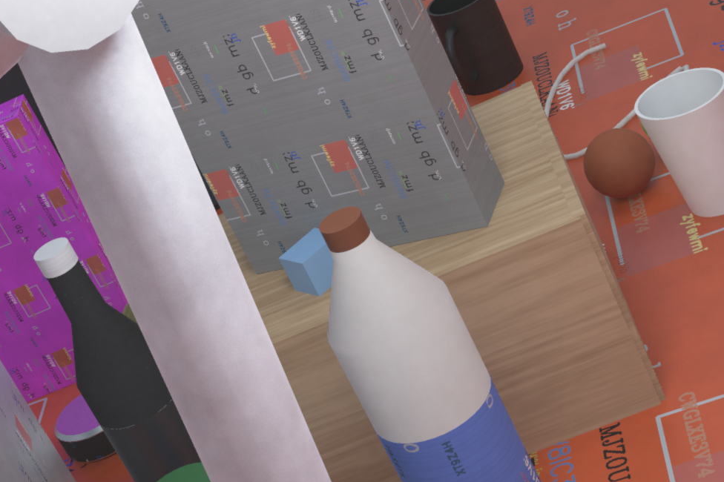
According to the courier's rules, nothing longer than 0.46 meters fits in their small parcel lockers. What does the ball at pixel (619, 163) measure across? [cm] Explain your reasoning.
Depth ≈ 161.0 cm
Endpoints: (583, 163), (655, 163)
Span in pixels = 655 - 583 = 72 px
Focal length ≈ 1750 px
Real span = depth · span in pixels / focal length = 161.0 · 72 / 1750 = 6.6 cm
